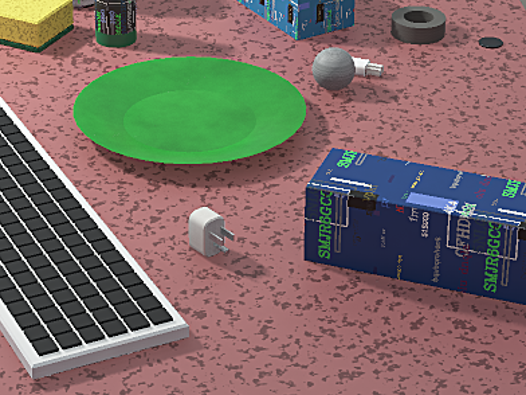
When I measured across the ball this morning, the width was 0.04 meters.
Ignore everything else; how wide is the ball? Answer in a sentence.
The true width of the ball is 0.04 meters.
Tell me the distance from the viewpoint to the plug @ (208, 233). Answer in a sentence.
Seen from the camera, the plug @ (208, 233) lies at a depth of 1.46 meters.
